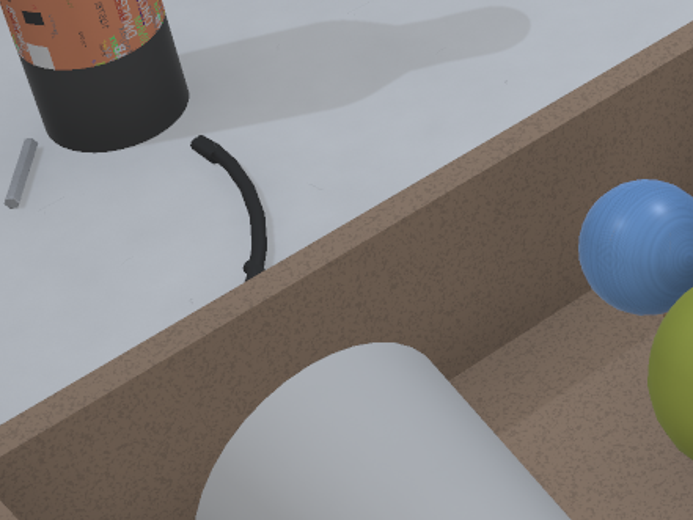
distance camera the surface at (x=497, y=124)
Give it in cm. 80.2 centimetres
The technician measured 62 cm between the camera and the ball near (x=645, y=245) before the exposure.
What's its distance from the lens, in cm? 62 centimetres
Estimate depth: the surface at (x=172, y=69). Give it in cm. 83.9 centimetres
